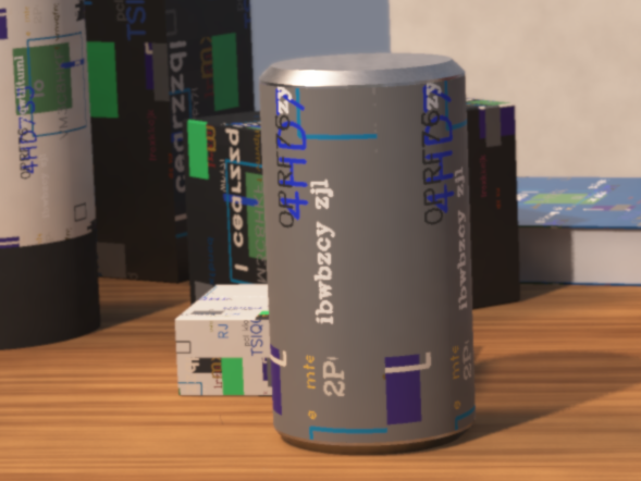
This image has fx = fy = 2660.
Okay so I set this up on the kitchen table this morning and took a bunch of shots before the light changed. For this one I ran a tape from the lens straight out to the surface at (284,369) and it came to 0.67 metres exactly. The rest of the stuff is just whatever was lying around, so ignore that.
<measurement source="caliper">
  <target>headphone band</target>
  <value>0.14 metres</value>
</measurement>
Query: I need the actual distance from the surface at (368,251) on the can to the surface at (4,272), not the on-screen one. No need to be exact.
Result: 0.19 metres
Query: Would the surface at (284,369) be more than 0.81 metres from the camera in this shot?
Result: No
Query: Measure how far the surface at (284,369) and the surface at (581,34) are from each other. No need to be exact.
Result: 1.06 metres
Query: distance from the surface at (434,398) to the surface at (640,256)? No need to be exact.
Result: 0.23 metres
